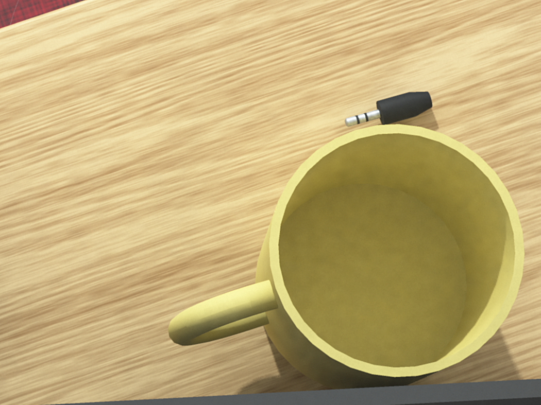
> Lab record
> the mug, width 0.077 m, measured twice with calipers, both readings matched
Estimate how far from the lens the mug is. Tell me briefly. The mug has a depth from the camera of 0.649 m.
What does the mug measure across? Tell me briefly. In reality, the mug is 0.077 m wide.
